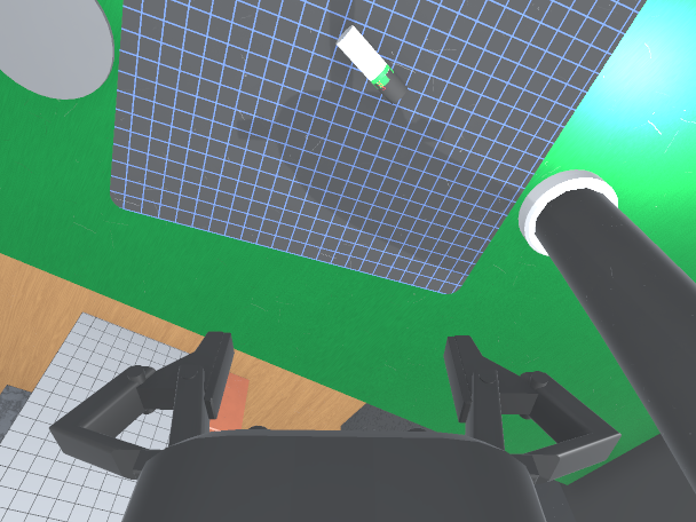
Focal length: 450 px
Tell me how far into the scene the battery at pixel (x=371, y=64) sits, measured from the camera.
35 cm
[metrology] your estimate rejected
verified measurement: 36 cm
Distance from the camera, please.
36 cm
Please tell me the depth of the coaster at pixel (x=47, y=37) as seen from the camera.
35.1 cm
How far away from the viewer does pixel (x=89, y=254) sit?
47.8 cm
